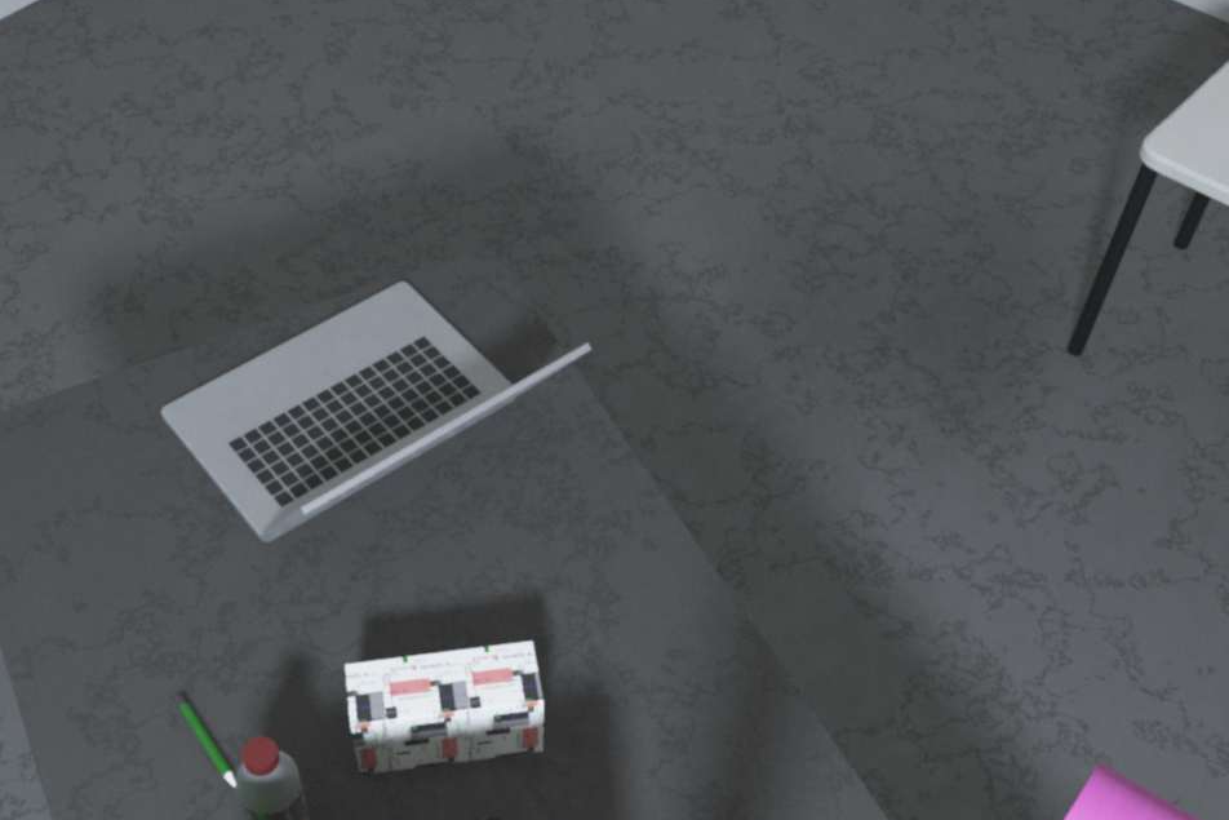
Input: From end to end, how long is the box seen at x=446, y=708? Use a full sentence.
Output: The true length of the box seen at x=446, y=708, not its pixel size, is 0.17 m.
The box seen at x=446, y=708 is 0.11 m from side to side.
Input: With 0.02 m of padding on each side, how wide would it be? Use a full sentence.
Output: It works out to 0.15 m.
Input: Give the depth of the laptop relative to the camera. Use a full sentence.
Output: The laptop has a depth from the camera of 1.68 m.
